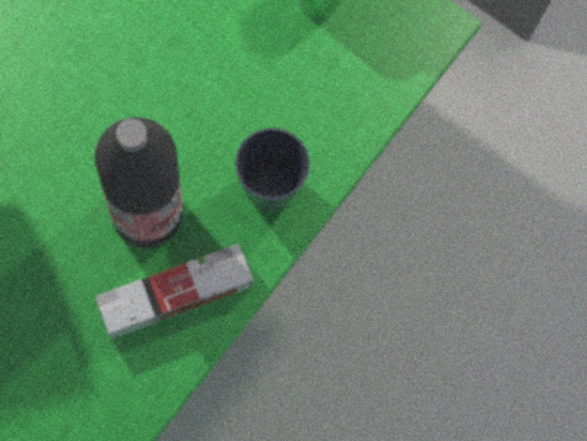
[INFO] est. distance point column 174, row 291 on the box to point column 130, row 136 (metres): 0.29
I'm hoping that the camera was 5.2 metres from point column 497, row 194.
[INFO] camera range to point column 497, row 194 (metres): 2.53
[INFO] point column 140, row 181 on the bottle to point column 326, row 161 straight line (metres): 0.34
